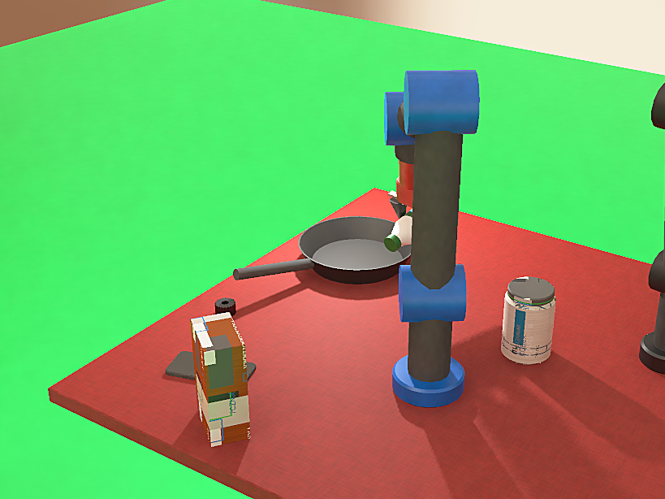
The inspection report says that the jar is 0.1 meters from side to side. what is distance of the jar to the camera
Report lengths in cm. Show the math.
True size = 10.0 cm (given)
Endpoints: (503, 318), (553, 323)
Apparent size = sqrt((553 - 503)^2 + (323 - 318)^2) = 50 px
Focal length: about 1030 px
Depth = focal length * true size / apparent size = 1030 * 10.0 / 50 = 206.0 cm
